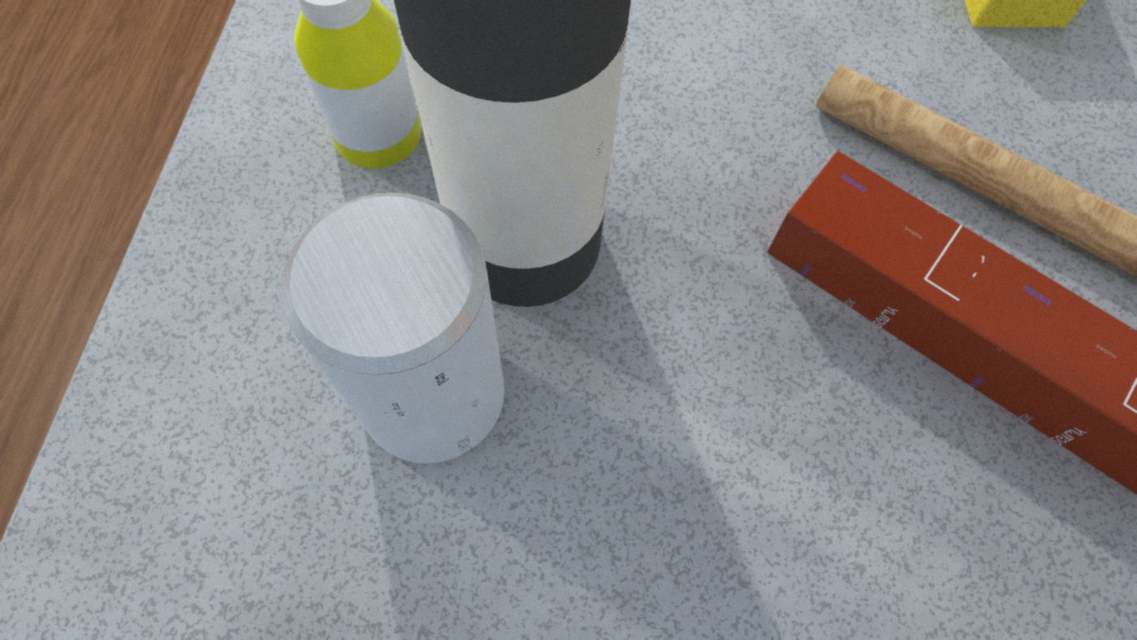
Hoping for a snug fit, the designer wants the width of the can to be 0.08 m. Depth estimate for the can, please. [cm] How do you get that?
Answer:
Real size ≈ 6.3 cm
Edge pixels: (331, 382), (485, 265)
Size in pixels = √((485 − 331)² + (382 − 265)²) = 193 px
Focal length ≈ 780 px
Depth = focal length × real size ÷ size in pixels = 780 × 6.3 ÷ 193 = 25.5 cm
